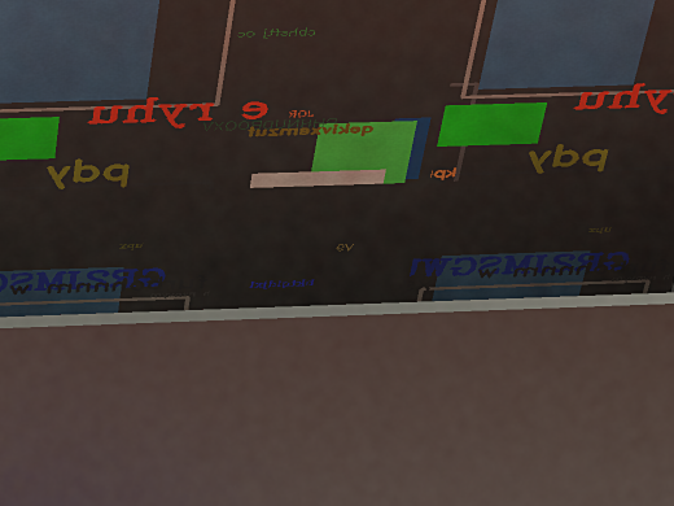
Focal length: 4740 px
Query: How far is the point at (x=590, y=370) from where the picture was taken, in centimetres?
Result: 90.5
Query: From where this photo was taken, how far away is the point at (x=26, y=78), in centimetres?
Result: 97.6
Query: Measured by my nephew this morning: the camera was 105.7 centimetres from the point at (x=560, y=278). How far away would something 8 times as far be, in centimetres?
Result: 845.6
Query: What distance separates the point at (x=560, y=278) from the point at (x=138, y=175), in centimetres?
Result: 10.7
